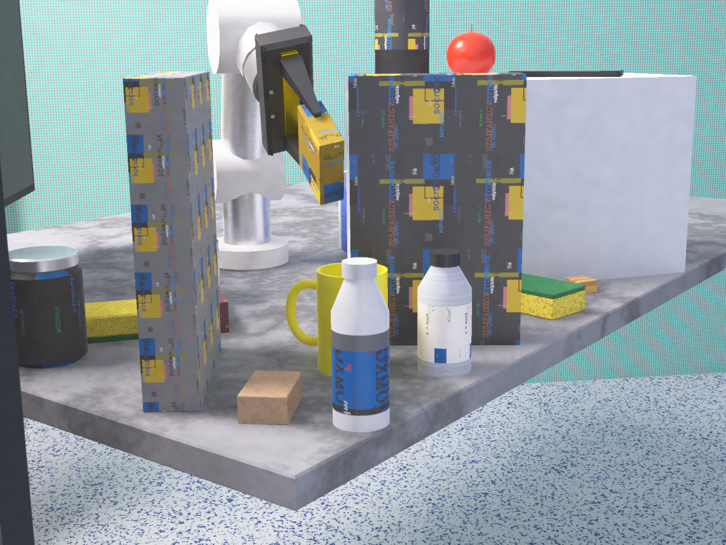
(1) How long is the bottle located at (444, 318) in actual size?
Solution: Approx. 5 inches
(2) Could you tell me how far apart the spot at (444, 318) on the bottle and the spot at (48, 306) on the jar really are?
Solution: Approx. 15.9 inches
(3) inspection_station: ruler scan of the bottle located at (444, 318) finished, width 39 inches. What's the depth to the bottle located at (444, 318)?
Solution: Approx. 38.9 inches
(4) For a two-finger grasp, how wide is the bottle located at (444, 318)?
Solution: About 2.1 inches, going by the photo. Is 39 inches a typo?
